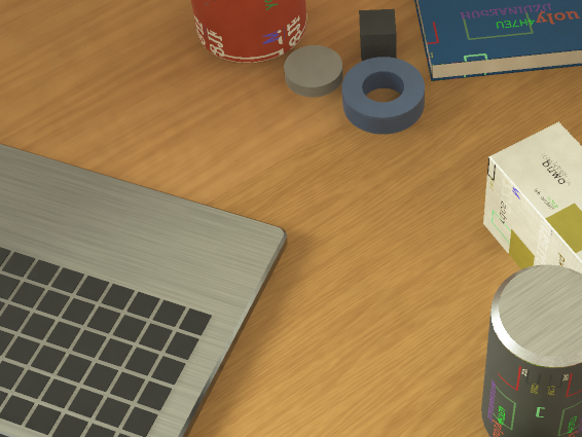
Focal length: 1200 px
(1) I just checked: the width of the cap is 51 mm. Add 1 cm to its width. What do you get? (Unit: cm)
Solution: 6.1 cm
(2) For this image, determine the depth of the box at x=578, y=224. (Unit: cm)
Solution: Roughly 85.7 cm
